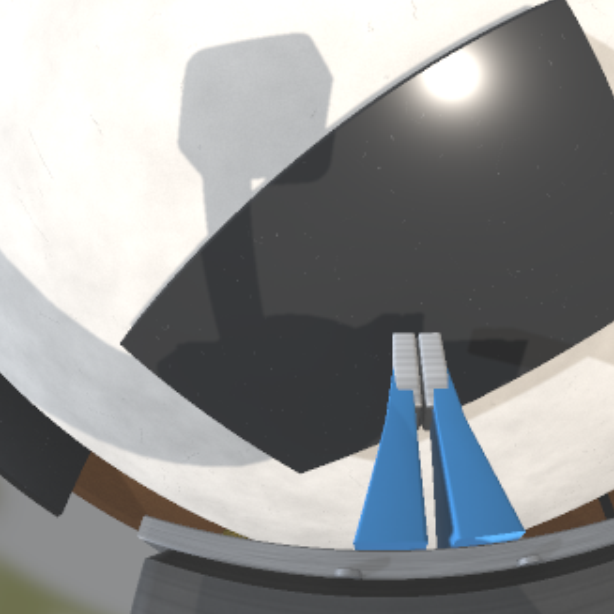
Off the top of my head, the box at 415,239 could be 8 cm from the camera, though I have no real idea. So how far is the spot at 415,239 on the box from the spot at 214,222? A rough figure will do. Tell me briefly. Around 8 cm, point to point.
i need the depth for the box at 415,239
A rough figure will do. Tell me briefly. Somewhere near 11 cm.
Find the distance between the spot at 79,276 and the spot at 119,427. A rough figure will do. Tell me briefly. approx 14 cm
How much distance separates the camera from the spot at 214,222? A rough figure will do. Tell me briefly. About 14 cm.
